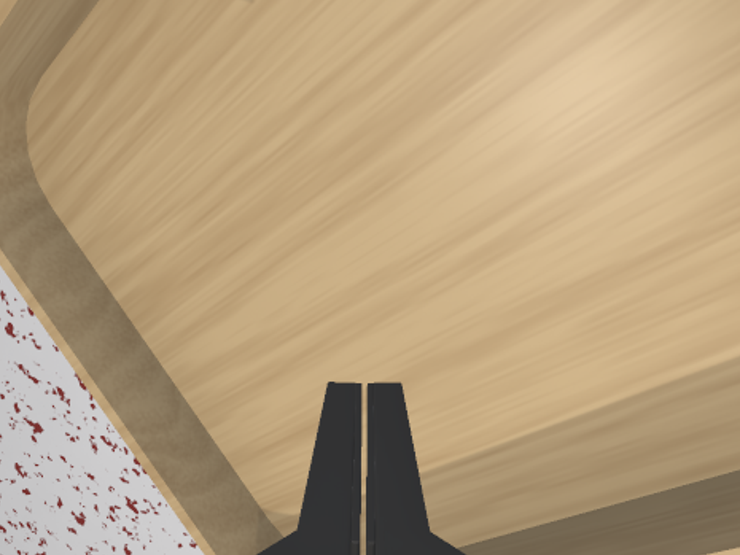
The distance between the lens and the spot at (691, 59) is 0.151 meters.
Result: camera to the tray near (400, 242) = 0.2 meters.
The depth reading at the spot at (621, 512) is 0.195 meters.
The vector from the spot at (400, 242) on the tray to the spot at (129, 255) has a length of 0.119 meters.
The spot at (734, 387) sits 0.175 meters from the camera.
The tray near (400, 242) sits 0.2 meters from the camera.
